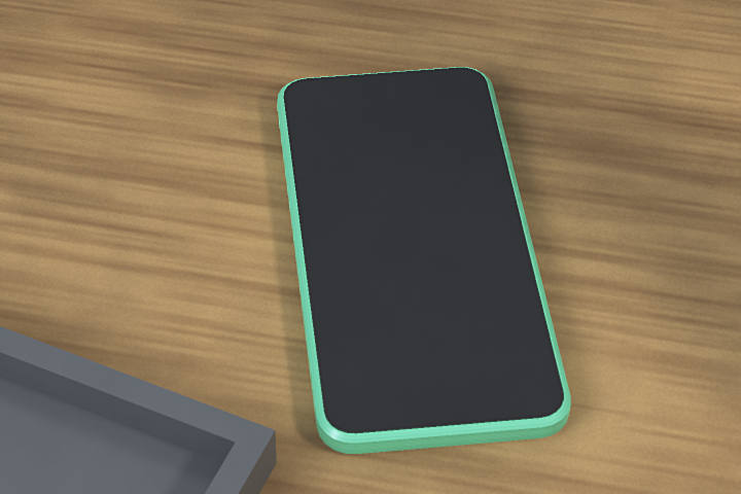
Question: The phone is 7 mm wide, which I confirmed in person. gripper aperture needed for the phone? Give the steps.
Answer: 7 mm can't be right, so I'll go by the picture.
Depth: about 48.5 cm
Edge pixels: (297, 273), (532, 244)
Span in the image = sqrt((532 - 297)^2 + (273 - 244)^2) = 237 px
Focal length: about 1690 px
True span = depth * span in the image / focal length = 48.5 * 237 / 1690 = 6.8 cm
